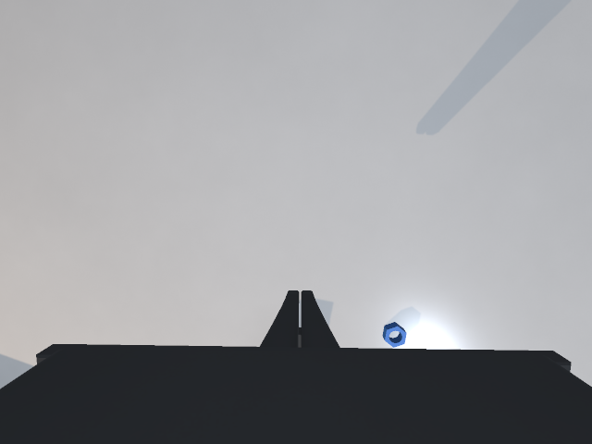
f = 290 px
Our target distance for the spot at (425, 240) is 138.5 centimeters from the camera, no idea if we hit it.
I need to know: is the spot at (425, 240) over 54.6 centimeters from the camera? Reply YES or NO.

NO

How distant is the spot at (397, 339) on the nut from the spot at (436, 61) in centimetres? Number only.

17.6

